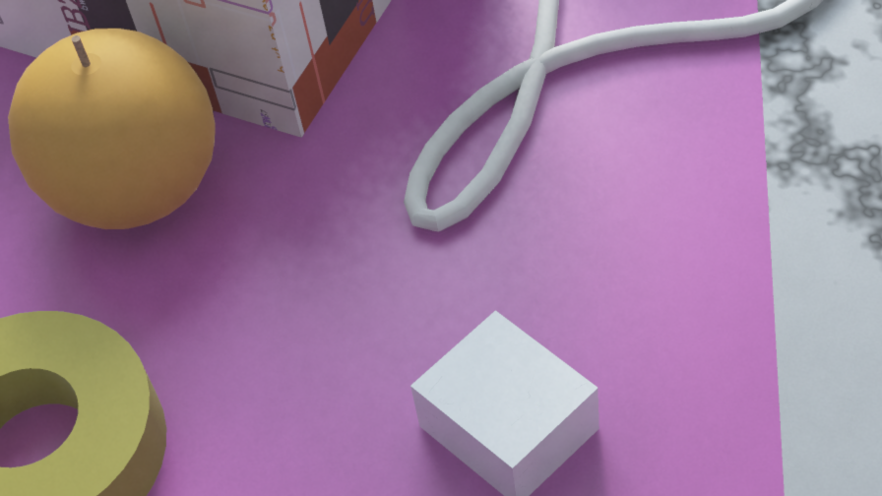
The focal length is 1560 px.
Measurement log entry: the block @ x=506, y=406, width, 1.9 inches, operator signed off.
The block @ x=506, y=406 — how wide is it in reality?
1.9 inches
